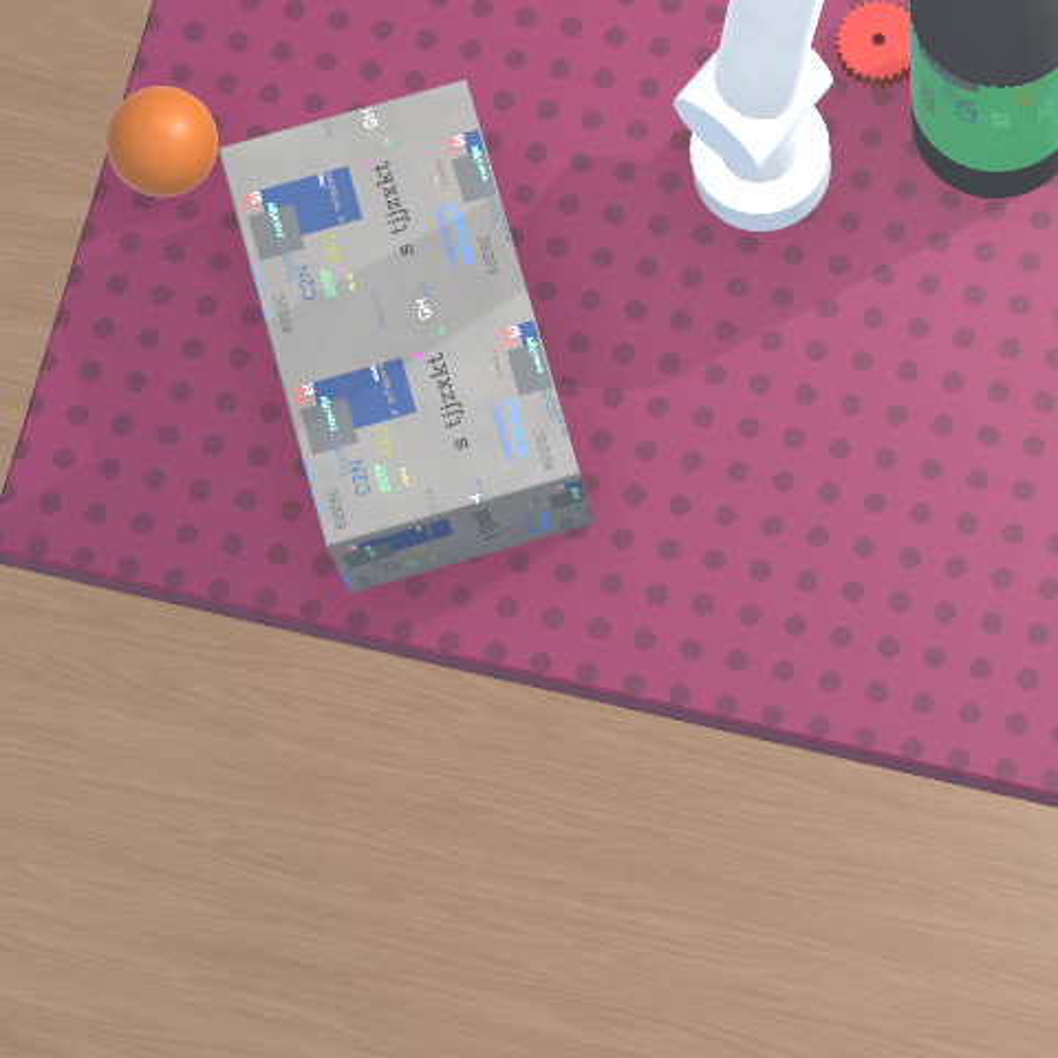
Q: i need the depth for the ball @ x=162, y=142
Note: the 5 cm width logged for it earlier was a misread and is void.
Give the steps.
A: Real span ≈ 5.5 cm
Opposite edges: (106, 142), (217, 142)
Span in the image = 217 - 106 = 111 px
Focal length ≈ 4180 px
Depth = focal length · real span / span in the image = 4180 · 5.5 / 111 = 207.1 cm
